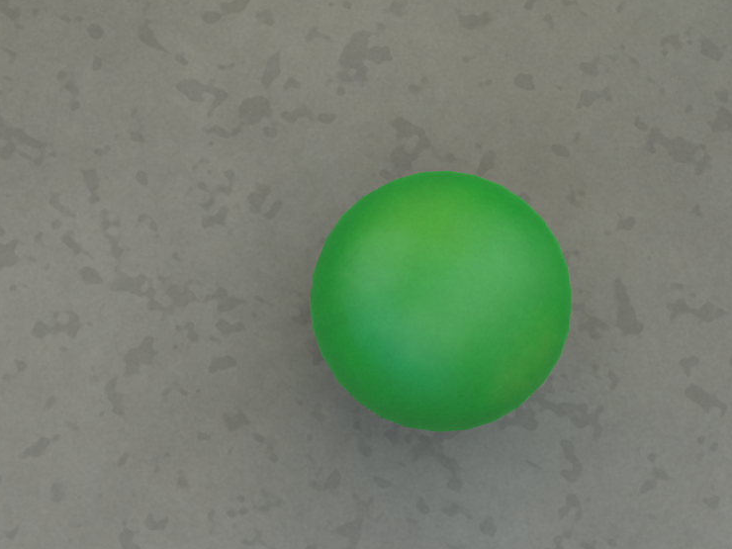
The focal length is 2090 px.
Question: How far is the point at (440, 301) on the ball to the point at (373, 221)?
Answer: 0.7 inches

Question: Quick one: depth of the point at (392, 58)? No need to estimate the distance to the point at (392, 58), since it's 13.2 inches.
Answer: 13.2 inches

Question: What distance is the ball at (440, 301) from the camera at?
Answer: 11.2 inches

